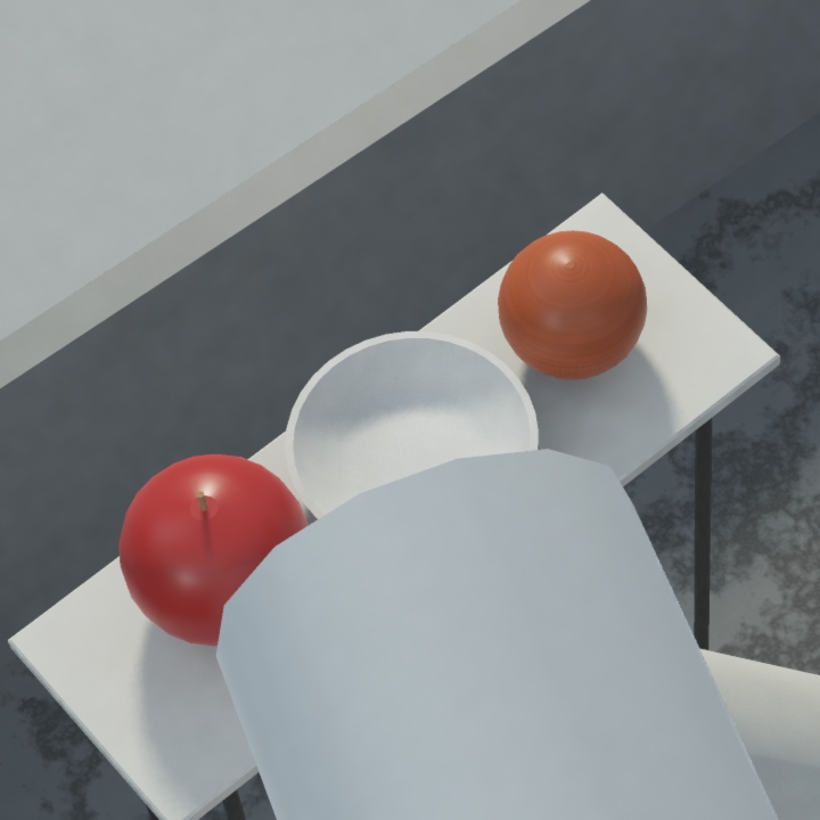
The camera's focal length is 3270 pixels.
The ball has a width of 0.06 m.
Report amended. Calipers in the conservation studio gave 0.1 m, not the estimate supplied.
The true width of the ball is 0.1 m.
